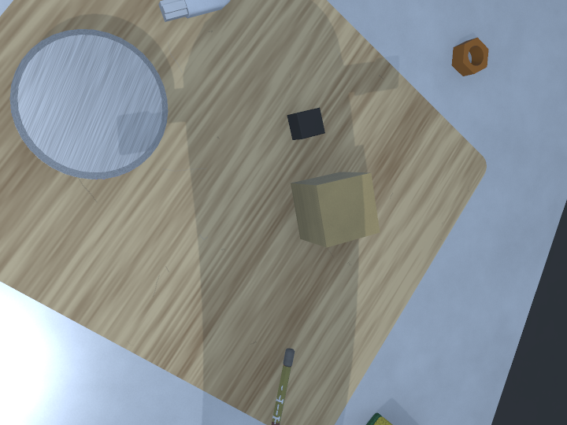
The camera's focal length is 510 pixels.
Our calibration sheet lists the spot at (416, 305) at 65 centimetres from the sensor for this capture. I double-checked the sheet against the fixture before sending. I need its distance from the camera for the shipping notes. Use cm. 65 cm
